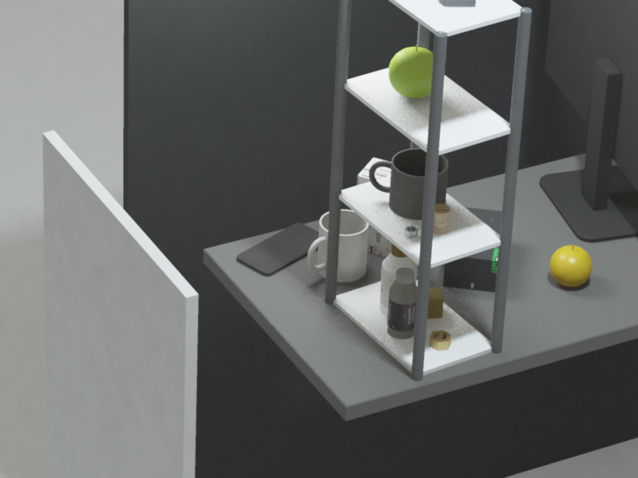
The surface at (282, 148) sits 17.2 feet from the camera.
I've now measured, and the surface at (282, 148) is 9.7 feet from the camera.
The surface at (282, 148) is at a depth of 9.7 feet.
